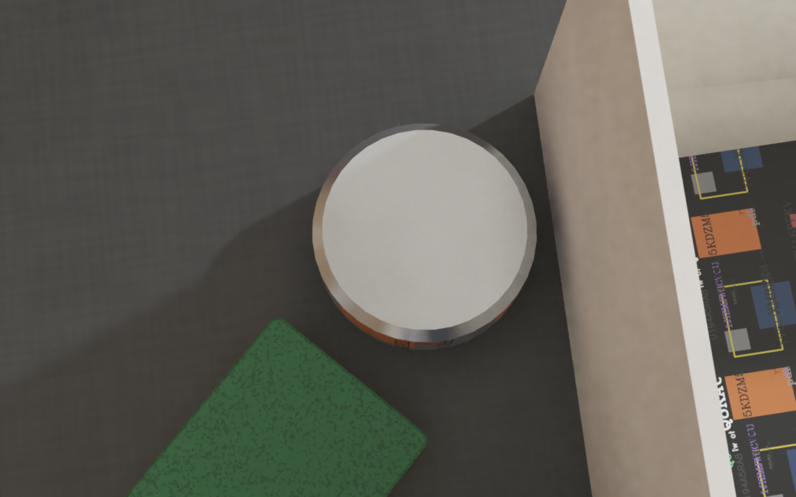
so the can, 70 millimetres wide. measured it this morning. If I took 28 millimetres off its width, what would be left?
That comes to 42 millimetres.
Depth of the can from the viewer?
The camera is 350 millimetres from the can.
